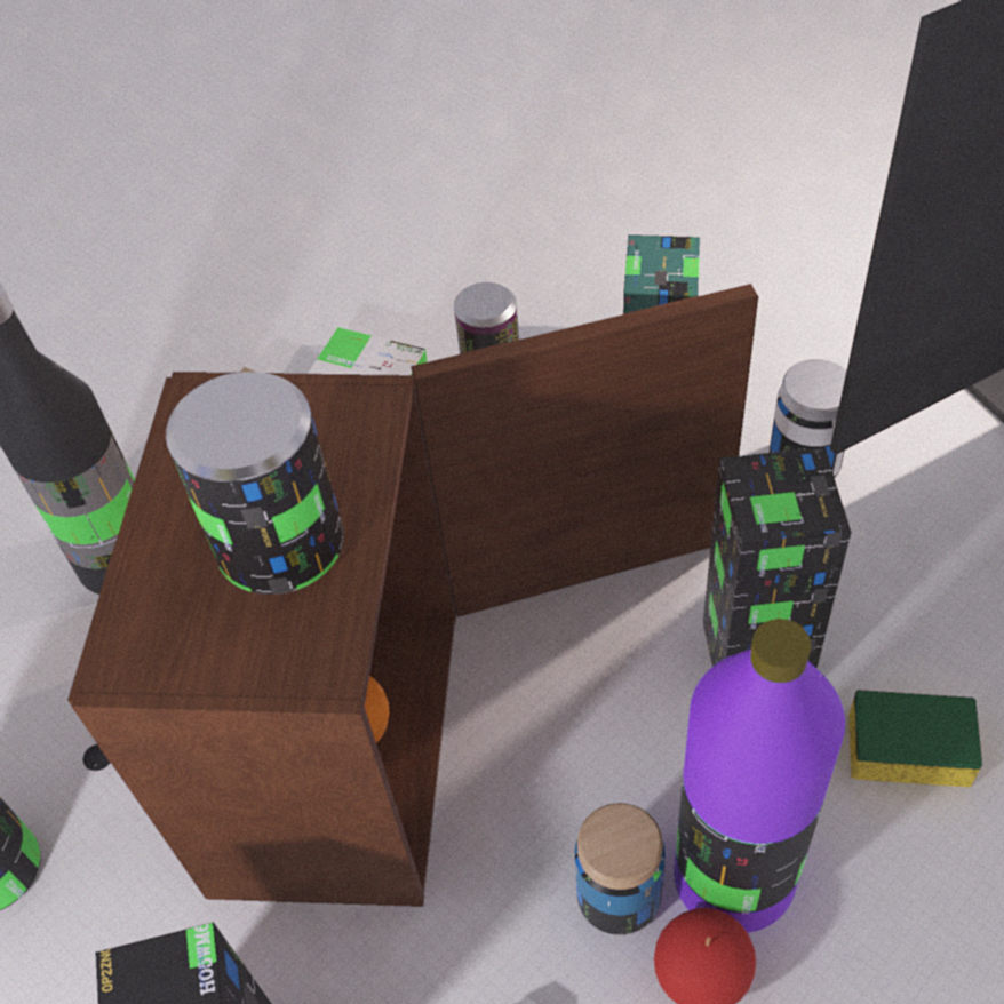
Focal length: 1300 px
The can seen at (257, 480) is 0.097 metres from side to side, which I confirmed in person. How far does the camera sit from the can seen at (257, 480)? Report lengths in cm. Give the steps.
Physical size: about 9.7 cm (given)
Edge pixels: (194, 510), (322, 456)
Apparent size = sqrt((322 - 194)^2 + (510 - 456)^2) = 139 px
Distance = focal length * physical size / apparent size = 1300 * 9.7 / 139 = 90.7 cm
